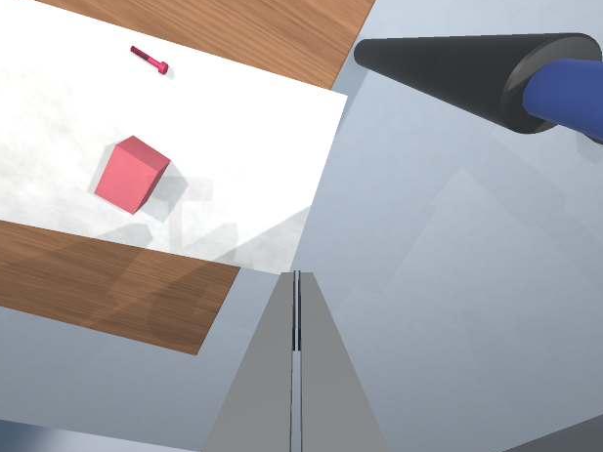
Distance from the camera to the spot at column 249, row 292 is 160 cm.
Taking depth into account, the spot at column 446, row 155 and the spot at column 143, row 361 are 241.3 cm apart.
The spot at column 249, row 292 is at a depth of 160 cm.
